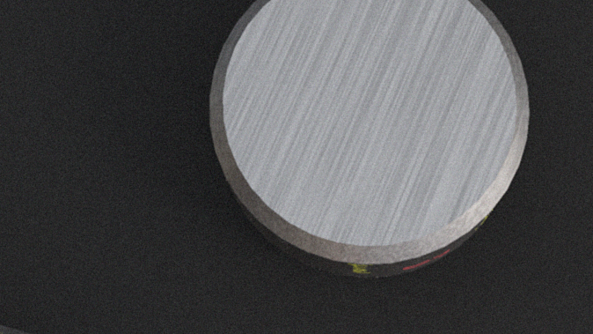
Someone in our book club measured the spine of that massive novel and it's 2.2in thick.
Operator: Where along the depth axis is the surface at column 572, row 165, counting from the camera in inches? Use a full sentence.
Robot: The range from the camera to the surface at column 572, row 165 is 12.2in.
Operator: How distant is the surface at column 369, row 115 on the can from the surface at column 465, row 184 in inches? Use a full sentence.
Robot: A string stretched from the surface at column 369, row 115 on the can to the surface at column 465, row 184 would measure 1.2in.
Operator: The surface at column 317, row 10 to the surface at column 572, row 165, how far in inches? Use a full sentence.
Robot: Measured in 3D, the distance from the surface at column 317, row 10 to the surface at column 572, row 165 is 3.5in.
